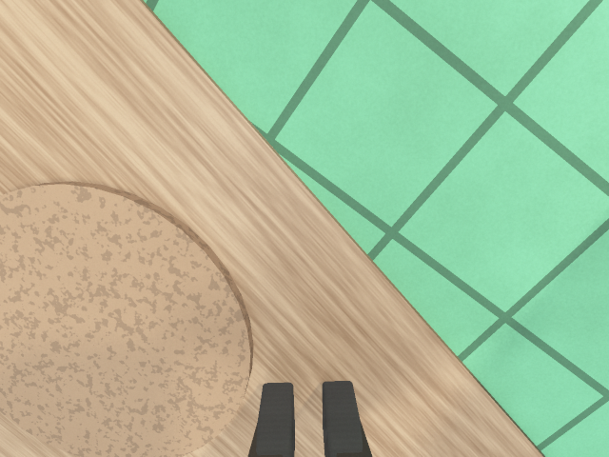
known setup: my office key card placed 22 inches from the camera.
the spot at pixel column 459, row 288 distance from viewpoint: 4 inches.
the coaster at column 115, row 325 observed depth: 4 inches.
